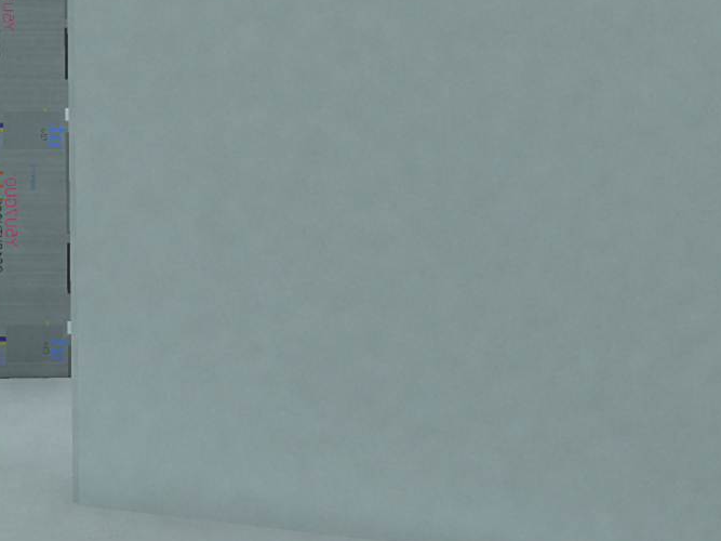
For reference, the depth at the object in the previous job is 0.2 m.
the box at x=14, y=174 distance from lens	2.33 m
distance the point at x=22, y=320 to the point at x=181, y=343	0.32 m
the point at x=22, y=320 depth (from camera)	2.34 m
